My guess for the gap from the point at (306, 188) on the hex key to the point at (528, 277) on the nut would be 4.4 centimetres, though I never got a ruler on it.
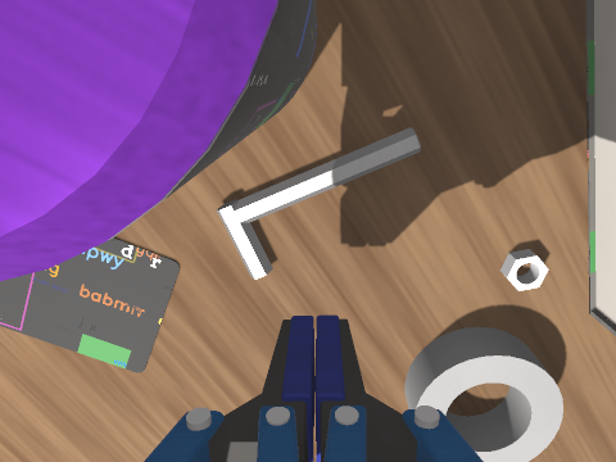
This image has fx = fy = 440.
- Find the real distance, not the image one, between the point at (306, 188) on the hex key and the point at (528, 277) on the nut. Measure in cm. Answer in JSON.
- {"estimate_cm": 8.9}
